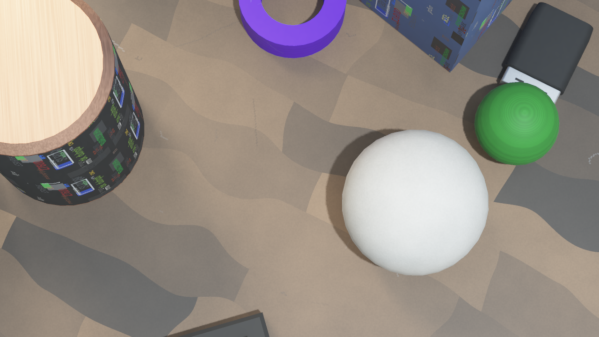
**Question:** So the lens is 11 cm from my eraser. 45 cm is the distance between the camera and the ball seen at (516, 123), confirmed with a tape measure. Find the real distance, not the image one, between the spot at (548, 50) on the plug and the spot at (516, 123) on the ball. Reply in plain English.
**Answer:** 4.7 cm

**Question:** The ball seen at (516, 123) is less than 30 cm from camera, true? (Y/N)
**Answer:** N.

